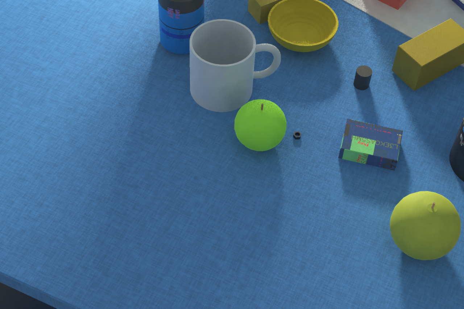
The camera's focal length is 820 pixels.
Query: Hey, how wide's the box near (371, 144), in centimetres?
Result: 7.3
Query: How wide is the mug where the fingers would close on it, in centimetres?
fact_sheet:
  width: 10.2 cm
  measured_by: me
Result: 10.2
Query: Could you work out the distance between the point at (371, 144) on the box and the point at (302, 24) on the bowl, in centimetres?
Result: 24.6
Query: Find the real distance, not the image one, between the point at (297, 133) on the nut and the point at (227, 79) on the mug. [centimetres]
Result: 11.9
